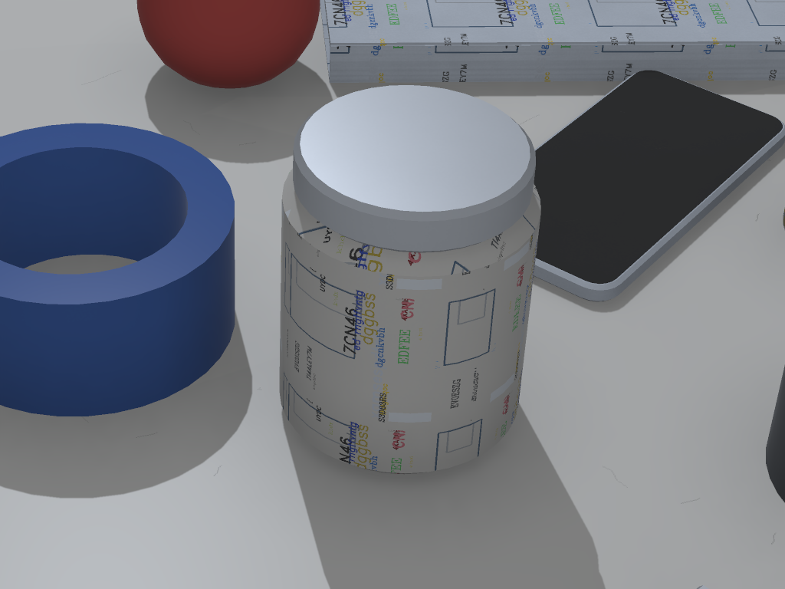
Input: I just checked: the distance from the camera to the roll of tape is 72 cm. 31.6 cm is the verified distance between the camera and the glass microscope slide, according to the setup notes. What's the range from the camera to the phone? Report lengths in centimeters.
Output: 88.3 cm
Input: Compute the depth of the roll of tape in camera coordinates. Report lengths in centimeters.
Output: 72 cm
